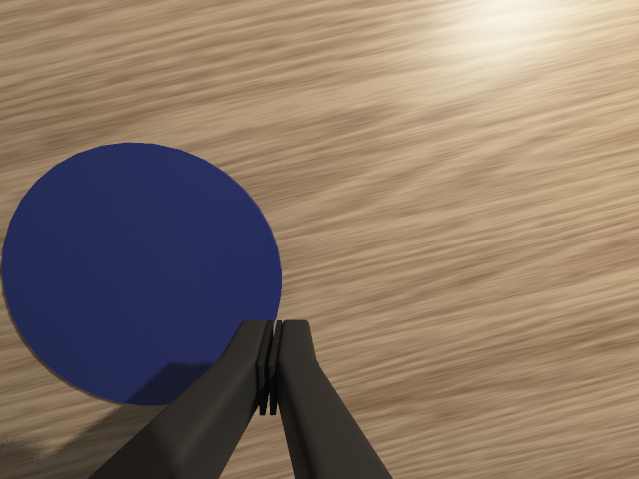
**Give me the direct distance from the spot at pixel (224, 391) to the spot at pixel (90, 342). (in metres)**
0.101 metres

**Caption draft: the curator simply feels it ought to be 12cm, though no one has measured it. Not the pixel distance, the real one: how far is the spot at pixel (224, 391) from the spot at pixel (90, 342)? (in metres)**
0.101 metres

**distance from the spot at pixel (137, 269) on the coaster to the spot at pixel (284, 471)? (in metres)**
0.109 metres

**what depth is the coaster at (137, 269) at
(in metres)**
0.132 metres

